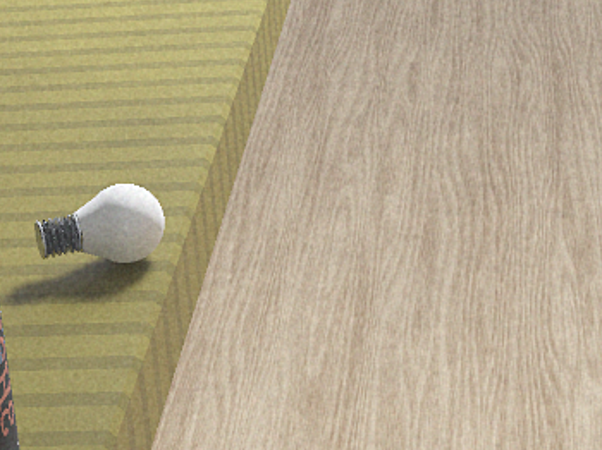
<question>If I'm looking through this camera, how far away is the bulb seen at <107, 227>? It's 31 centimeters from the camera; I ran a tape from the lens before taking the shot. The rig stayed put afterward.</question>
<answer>31 centimeters</answer>
